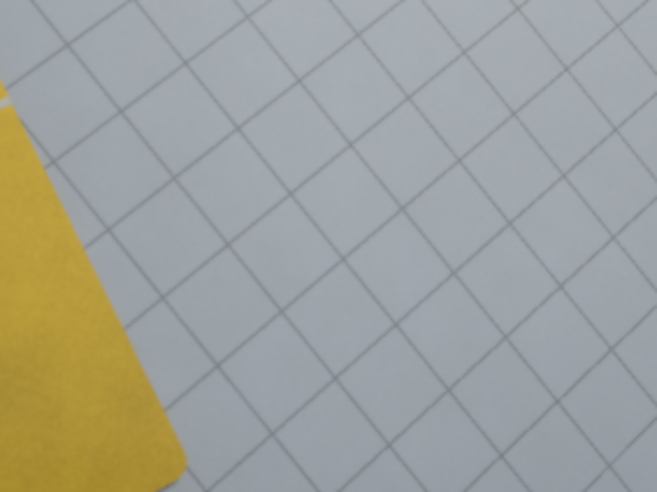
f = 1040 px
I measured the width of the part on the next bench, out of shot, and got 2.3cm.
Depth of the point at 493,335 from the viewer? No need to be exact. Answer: 19cm.
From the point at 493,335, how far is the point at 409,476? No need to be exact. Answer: 3cm.
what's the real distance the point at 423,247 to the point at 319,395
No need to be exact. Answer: 3cm.
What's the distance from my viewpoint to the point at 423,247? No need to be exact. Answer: 18cm.
